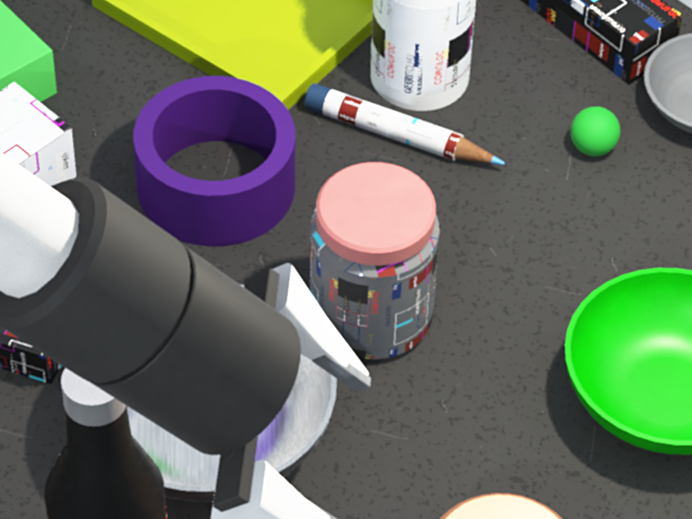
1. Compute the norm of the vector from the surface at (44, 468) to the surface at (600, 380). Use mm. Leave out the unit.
328
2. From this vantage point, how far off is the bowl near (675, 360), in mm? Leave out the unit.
1463
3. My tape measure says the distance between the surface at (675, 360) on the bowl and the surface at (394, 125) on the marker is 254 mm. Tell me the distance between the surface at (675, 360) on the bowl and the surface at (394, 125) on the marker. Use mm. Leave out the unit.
254
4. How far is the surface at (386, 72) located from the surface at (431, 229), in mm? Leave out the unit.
215
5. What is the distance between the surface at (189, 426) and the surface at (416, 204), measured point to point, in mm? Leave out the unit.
519
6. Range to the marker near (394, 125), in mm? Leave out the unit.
1636
